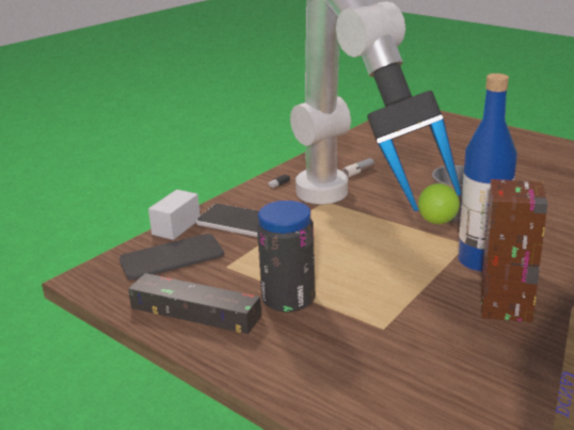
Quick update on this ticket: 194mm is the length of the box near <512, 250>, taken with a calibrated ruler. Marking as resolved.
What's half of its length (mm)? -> 97mm
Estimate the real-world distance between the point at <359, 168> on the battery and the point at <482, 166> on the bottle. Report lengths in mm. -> About 424mm
